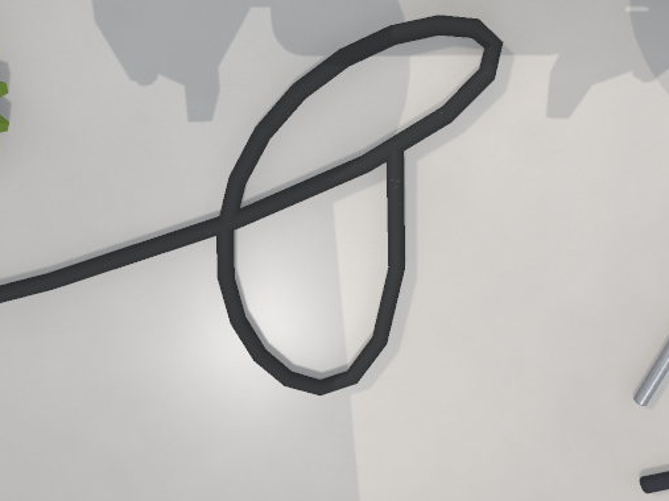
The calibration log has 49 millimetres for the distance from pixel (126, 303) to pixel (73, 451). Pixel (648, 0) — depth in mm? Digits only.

137

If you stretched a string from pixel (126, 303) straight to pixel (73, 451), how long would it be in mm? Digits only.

49

